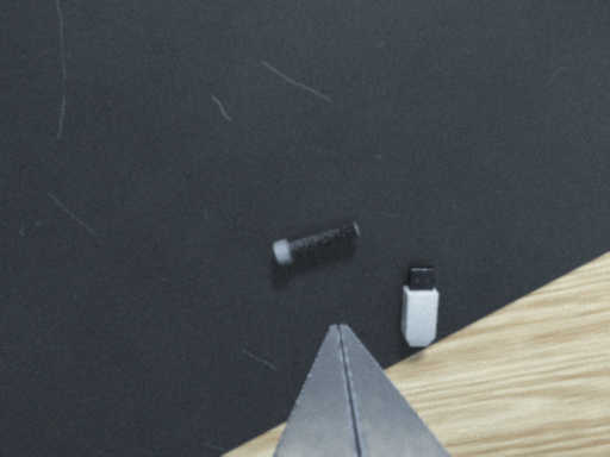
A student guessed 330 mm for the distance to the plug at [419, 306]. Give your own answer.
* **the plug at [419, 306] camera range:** 188 mm.
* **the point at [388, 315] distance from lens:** 201 mm.
